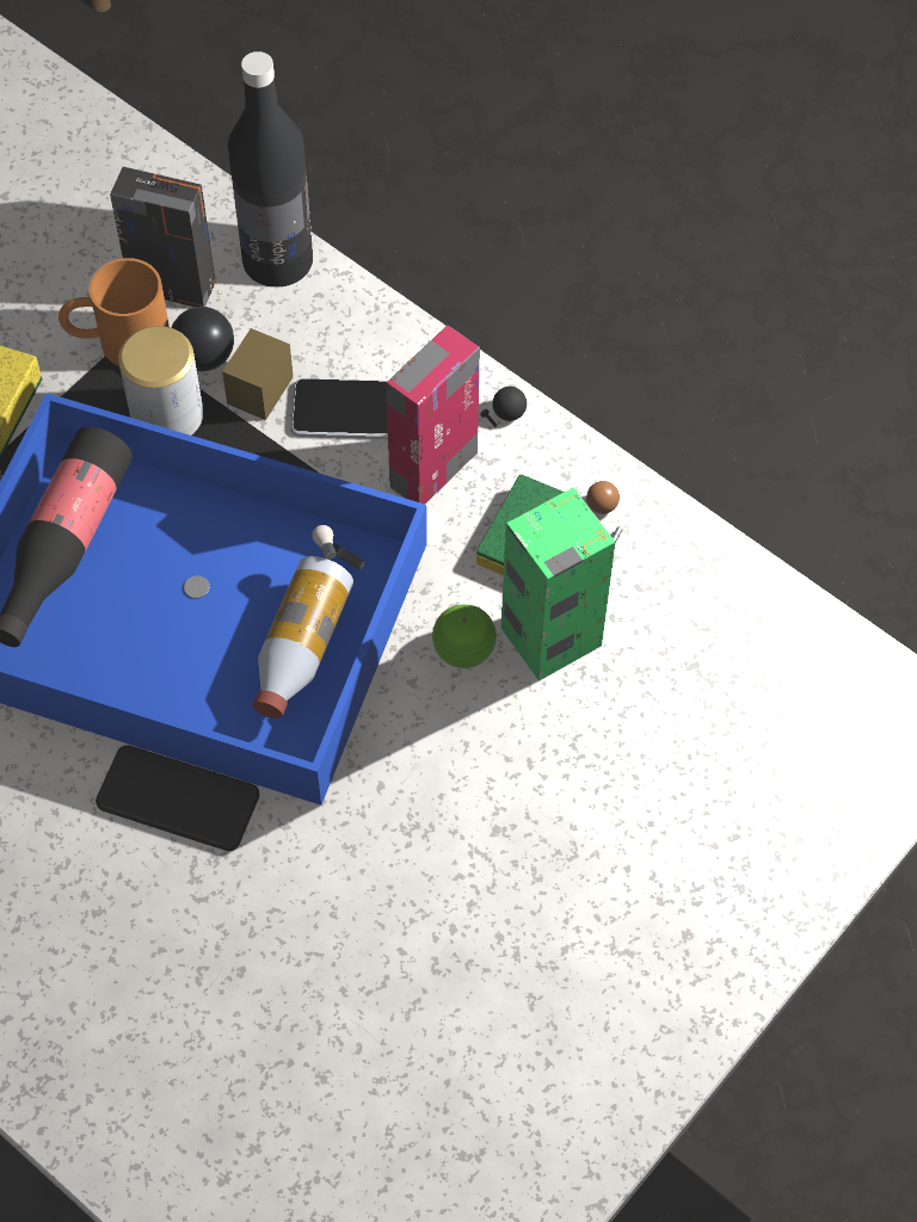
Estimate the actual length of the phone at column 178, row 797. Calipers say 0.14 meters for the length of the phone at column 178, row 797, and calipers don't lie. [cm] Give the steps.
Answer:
Physical span ~ 14.0 cm (your figure)
There's nothing to calculate: the length is 14.0 cm.
